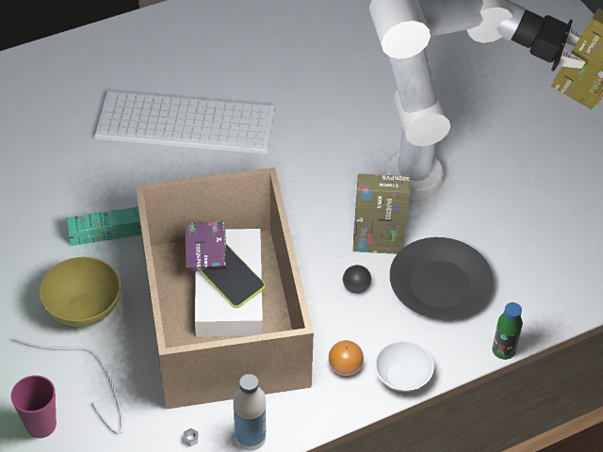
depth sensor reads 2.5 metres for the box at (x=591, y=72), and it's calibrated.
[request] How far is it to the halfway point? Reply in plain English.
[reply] It works out to 1.25 metres.
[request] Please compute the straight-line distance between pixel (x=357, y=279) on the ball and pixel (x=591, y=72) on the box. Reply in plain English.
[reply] Straight line: 0.59 metres.
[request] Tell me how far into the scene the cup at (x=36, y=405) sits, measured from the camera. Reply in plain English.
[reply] 2.3 metres.
